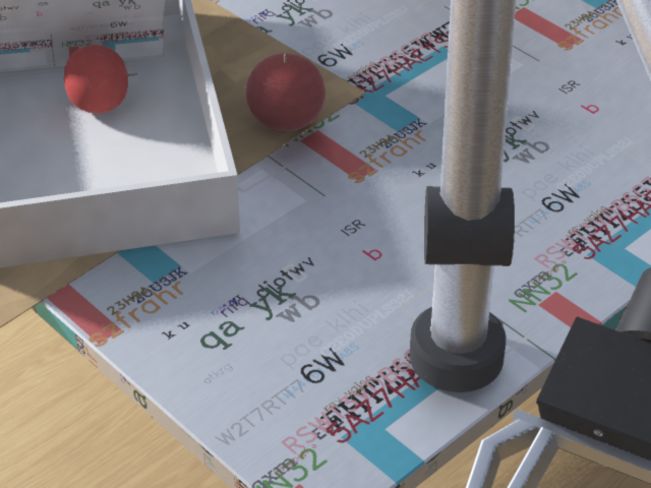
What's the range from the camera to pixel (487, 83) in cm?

approximately 115.2 centimeters

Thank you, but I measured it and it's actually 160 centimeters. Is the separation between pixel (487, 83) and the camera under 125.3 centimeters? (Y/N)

N

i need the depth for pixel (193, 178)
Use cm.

approximately 197.8 centimeters

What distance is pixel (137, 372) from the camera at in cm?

approximately 187.6 centimeters

